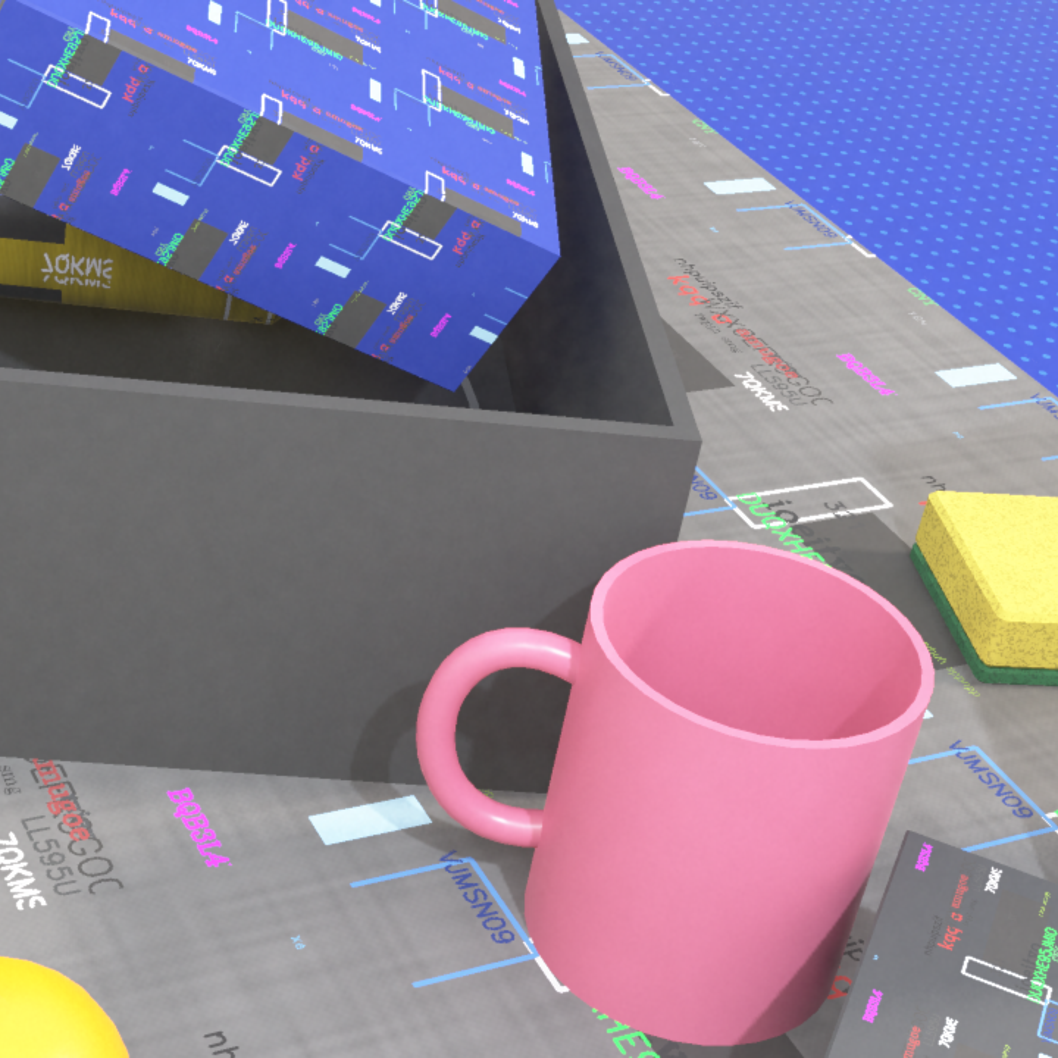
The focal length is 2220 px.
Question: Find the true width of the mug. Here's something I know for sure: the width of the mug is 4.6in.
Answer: 4.6in

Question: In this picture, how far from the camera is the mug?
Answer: ~20.3in

